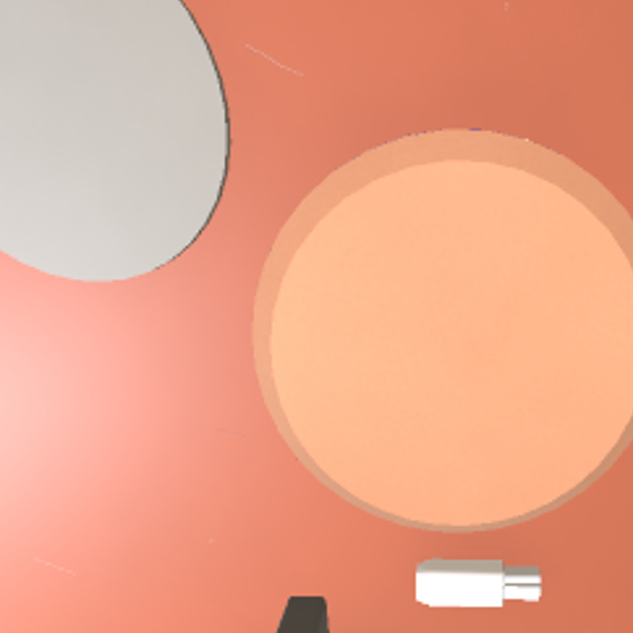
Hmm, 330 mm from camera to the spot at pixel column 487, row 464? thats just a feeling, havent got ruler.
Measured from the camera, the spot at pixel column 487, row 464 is 94 mm away.
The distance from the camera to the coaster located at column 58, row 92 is 221 mm.
